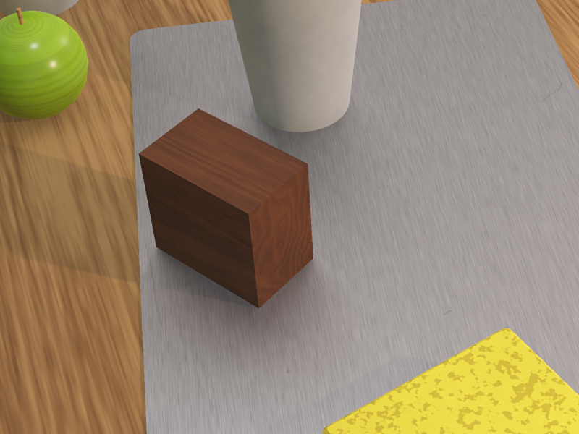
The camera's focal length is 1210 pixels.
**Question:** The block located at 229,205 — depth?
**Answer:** 572mm

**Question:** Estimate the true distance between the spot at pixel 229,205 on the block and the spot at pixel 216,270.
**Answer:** 56mm

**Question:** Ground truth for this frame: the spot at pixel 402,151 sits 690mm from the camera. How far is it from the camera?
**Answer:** 690mm

